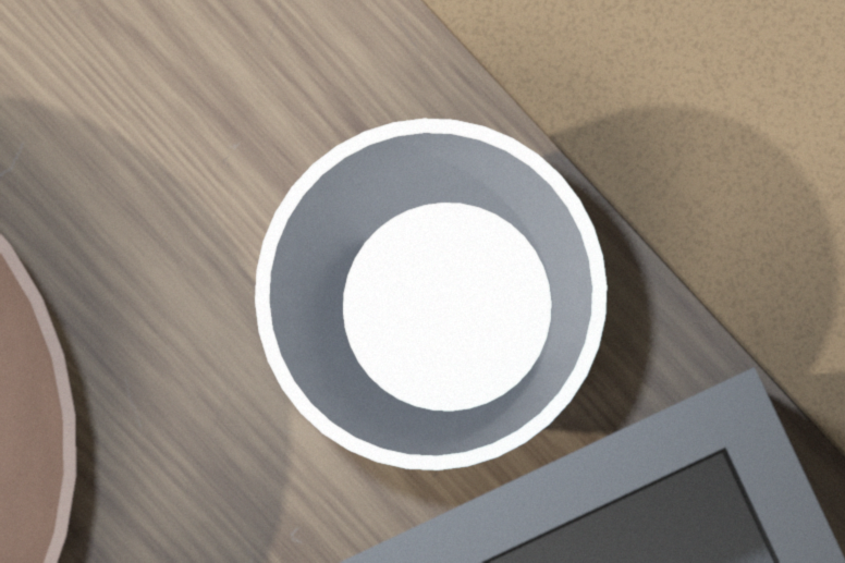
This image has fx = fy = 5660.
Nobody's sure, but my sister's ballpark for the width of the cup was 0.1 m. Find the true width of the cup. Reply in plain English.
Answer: 0.08 m or so.
